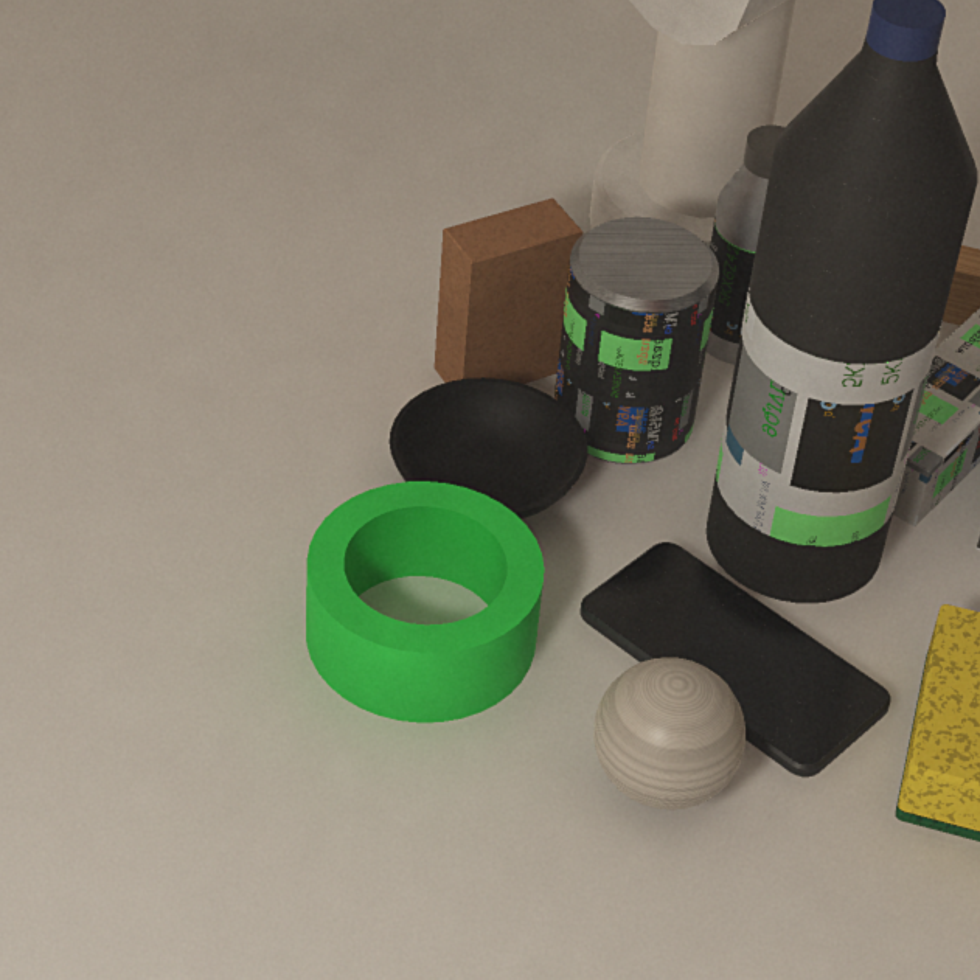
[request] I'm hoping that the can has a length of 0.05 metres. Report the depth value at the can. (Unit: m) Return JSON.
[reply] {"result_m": 1.142}
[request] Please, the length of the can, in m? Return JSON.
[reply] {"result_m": 0.126}
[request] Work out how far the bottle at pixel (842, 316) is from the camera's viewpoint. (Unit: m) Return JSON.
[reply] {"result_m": 1.016}
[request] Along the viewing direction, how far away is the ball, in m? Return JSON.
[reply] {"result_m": 0.998}
